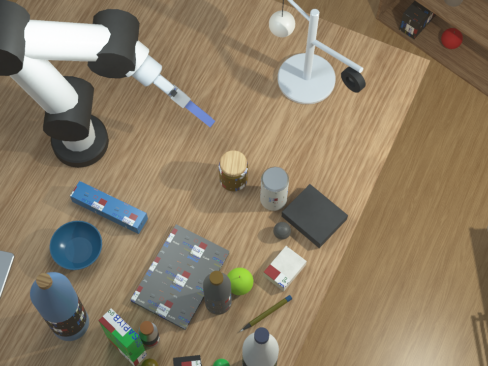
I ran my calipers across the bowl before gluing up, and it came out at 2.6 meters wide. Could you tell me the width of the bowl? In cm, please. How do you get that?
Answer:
2.6 meters can't be right, so I'll go by the picture.
Distance from the camera: about 213.7 cm
Opposite edges: (50, 245), (101, 245)
Span in the image = 101 - 50 = 51 px
Focal length: about 900 px
Actual span = distance from the camera * span in the image / focal length = 213.7 * 51 / 900 = 12.1 cm
